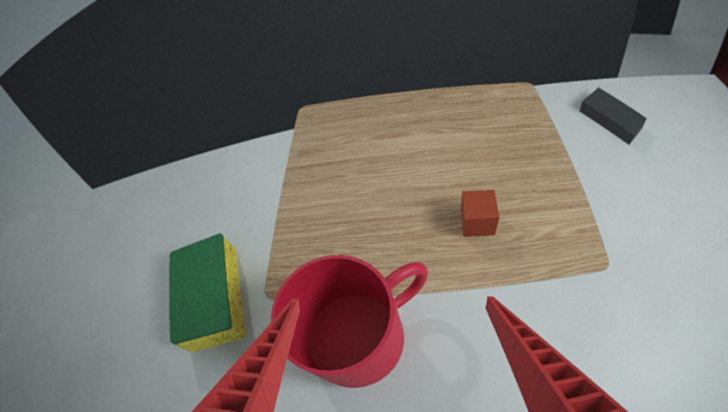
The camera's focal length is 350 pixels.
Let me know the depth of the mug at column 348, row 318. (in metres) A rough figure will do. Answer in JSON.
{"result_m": 0.31}
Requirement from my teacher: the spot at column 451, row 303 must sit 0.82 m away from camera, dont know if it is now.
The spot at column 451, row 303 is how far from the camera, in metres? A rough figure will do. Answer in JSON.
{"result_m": 0.3}
